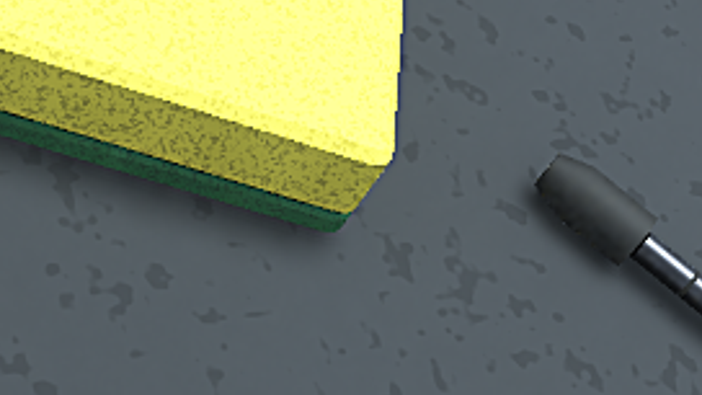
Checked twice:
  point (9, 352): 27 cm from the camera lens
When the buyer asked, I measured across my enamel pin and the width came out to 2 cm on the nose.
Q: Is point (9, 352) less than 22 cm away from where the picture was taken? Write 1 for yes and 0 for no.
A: 0
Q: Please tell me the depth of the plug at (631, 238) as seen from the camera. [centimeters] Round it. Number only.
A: 33
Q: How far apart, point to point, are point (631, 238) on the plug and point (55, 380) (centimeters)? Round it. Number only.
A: 13
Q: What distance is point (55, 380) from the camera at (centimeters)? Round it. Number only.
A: 27
